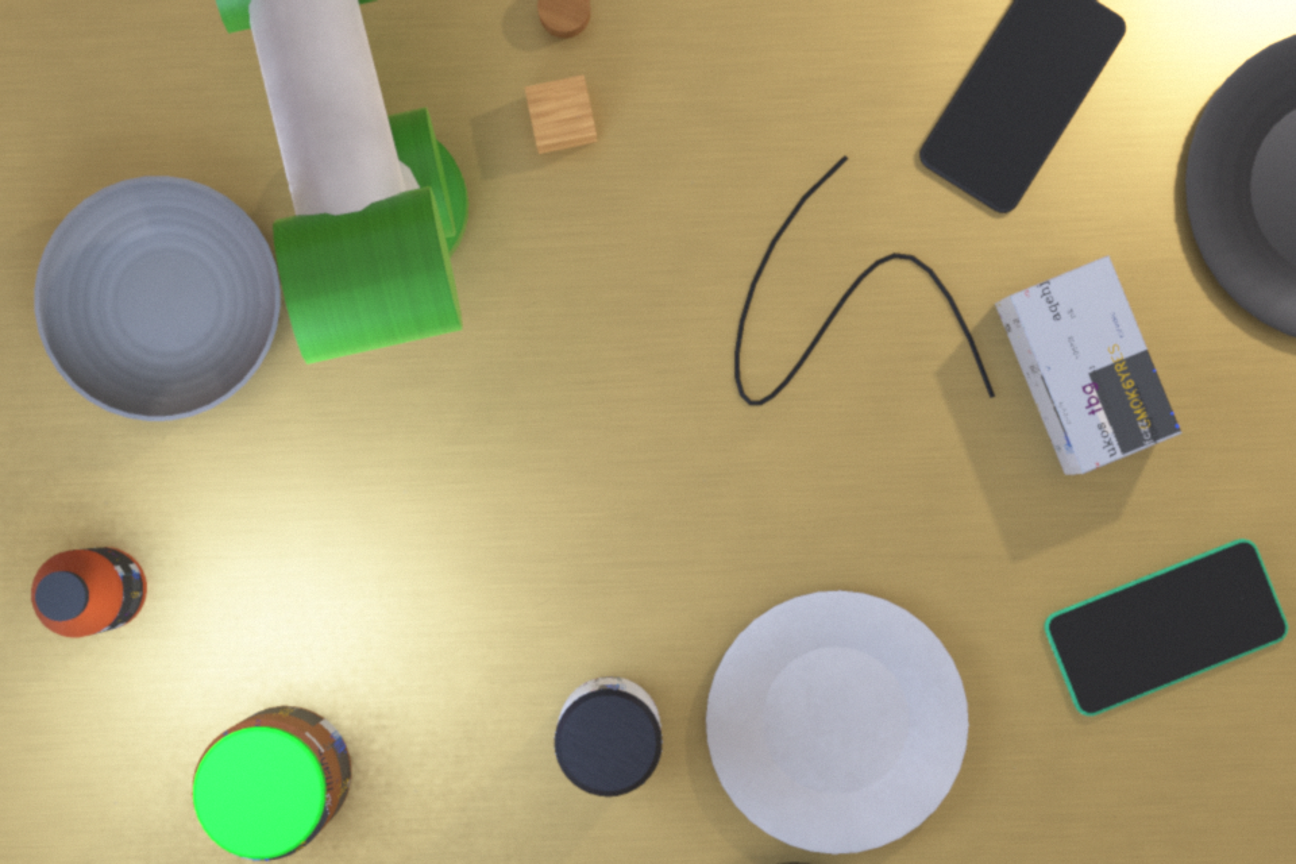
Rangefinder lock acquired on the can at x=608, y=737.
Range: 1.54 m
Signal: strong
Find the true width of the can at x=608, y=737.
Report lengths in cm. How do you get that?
Depth ≈ 154.0 cm (your figure)
Edges: (555, 736), (660, 736)
Apparent span = 660 − 555 = 105 px
Focal length ≈ 2800 px
Actual span = depth × apparent span ÷ focal length = 154.0 × 105 ÷ 2800 = 5.8 cm
